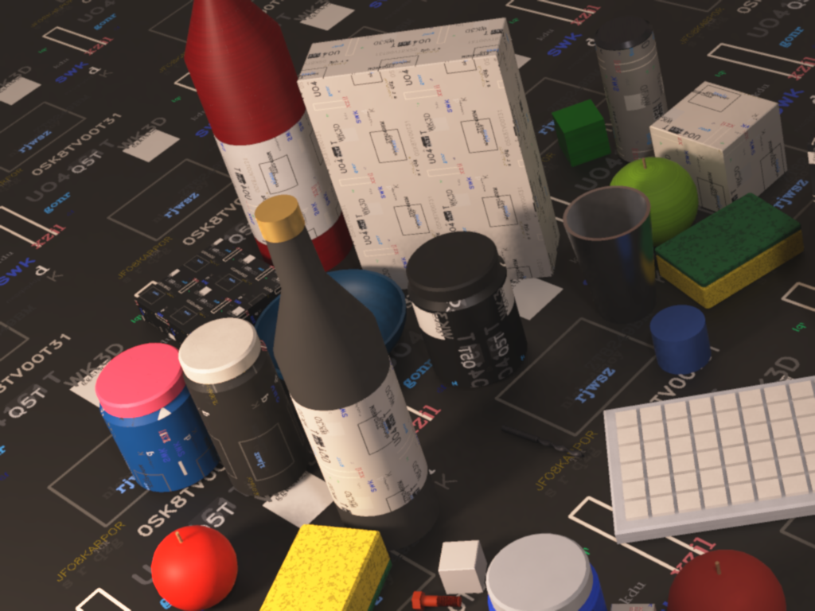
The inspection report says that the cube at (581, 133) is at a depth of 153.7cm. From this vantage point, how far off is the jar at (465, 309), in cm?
about 129.3cm
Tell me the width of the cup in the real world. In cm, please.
about 6.2cm
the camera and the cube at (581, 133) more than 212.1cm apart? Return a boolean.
false
